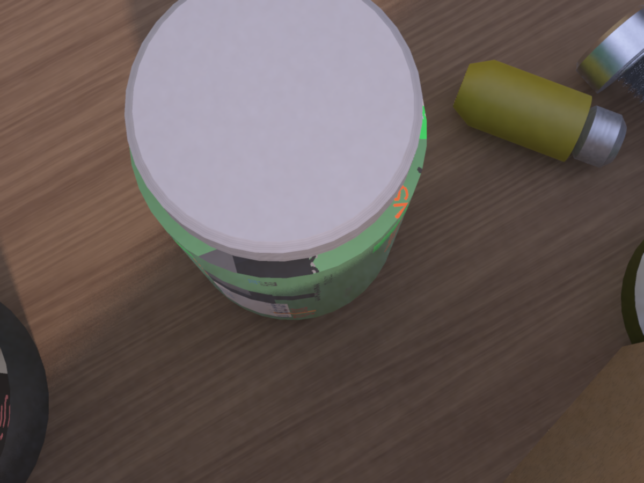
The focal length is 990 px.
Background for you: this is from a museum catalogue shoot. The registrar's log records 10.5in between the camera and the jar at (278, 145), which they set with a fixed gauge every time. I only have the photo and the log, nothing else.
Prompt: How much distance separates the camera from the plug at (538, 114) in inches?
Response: 16.2

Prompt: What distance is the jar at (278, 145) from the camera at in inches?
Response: 10.5

